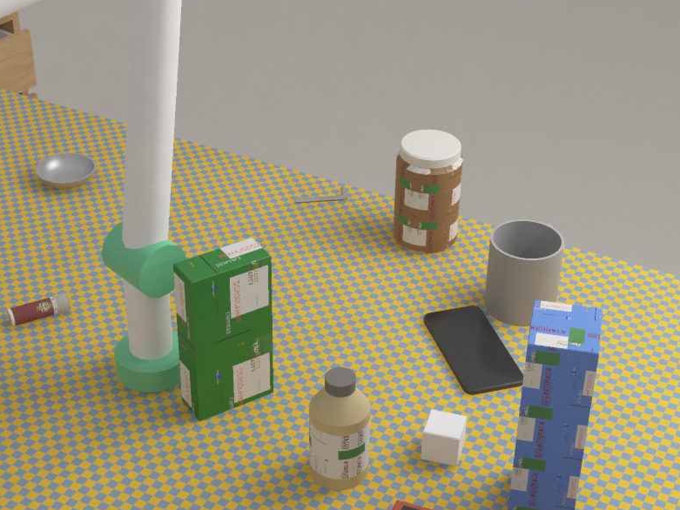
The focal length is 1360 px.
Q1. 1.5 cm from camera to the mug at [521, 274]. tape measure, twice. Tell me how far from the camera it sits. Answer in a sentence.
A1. About 1.5 m, going by the photo. Is 1.5 cm a typo?

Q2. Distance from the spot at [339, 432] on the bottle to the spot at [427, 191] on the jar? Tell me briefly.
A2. Just about 0.4 m.

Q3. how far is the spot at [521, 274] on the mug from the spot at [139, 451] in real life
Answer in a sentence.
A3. I get 0.5 m.

